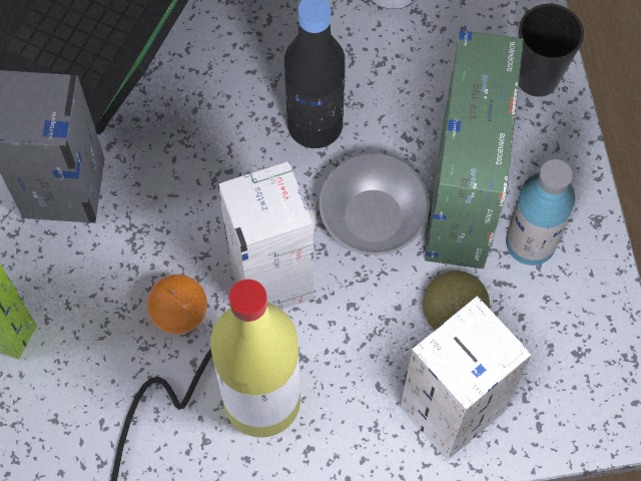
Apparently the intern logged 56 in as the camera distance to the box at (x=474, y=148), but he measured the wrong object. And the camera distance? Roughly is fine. ~50 in
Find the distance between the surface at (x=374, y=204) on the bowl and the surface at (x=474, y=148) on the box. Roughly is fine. ~8 in
